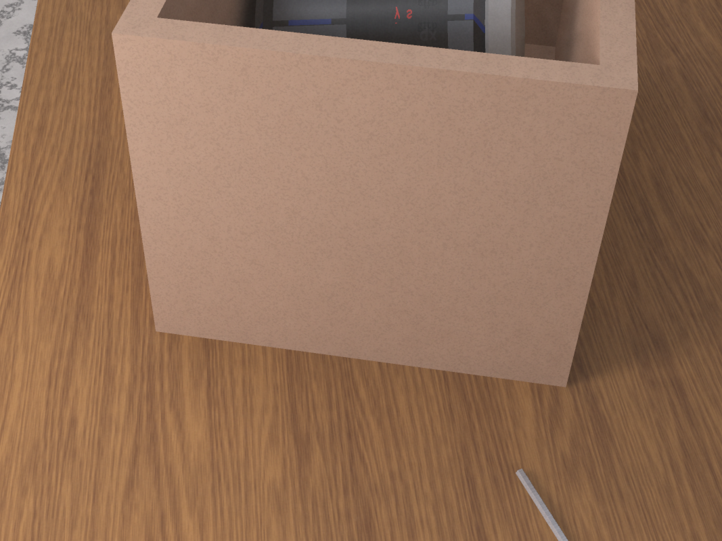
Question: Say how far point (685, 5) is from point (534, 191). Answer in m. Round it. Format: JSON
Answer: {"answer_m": 0.39}

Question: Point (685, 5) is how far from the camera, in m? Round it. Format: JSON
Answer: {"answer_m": 0.78}

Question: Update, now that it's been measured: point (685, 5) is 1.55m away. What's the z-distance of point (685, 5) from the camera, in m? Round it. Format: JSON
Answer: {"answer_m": 1.55}

